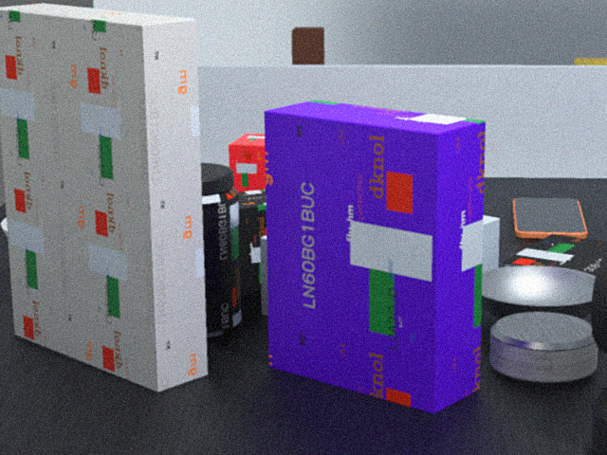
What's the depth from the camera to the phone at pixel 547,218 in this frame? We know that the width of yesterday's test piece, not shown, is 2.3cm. approx. 152.5cm
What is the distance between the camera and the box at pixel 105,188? approx. 104.9cm
